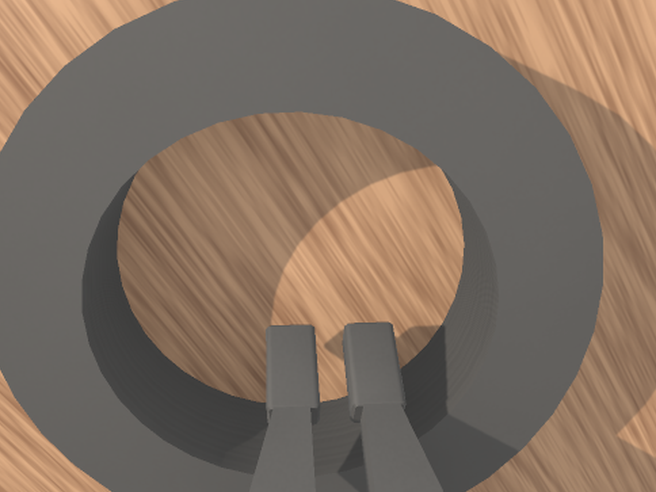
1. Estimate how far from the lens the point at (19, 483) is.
That's 15.2 cm.
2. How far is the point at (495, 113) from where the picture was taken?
Depth: 9.6 cm.
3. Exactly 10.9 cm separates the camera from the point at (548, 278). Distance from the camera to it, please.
10.9 cm from the camera.
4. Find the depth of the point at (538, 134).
Depth: 9.8 cm.
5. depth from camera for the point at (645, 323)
The camera is 14.3 cm from the point at (645, 323).
